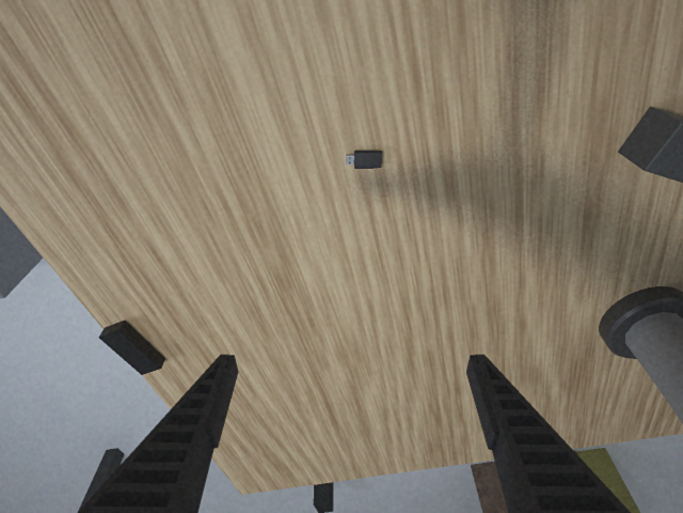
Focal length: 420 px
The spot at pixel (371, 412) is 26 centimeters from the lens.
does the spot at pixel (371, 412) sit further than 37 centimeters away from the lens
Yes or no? No.
